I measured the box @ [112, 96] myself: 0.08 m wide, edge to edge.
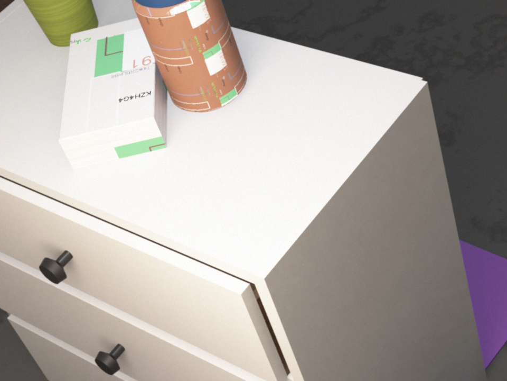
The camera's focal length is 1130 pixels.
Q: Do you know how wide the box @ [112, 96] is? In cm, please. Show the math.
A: Actual size ≈ 8.0 cm (as stated)
There's nothing to calculate: the width is 8.0 cm.
